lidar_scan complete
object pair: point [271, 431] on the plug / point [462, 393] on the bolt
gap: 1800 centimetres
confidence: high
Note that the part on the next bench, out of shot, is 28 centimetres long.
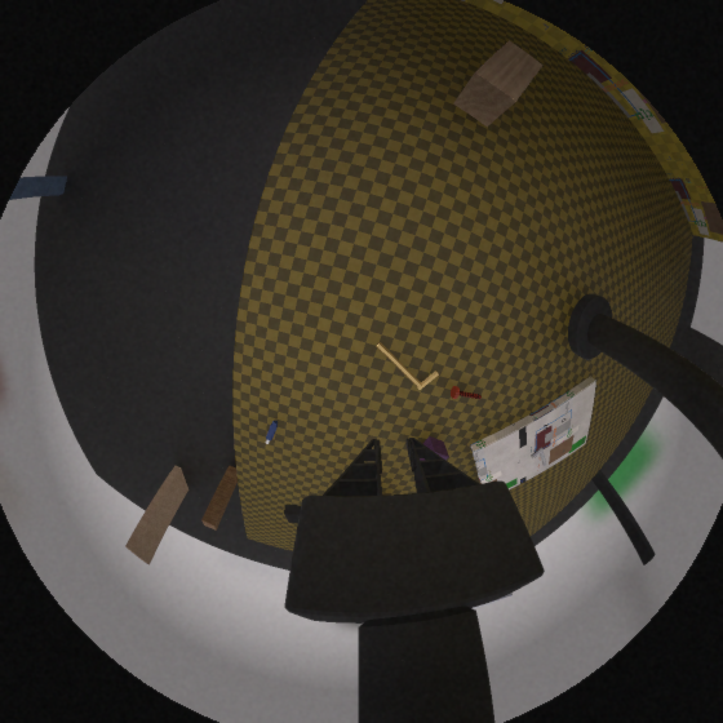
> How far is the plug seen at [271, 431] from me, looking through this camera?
28.5 centimetres
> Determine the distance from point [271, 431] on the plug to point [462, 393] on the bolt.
About 23.8 centimetres, going by the photo. Is 1800 centimetres a typo?
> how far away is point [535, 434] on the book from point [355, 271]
33.3 centimetres
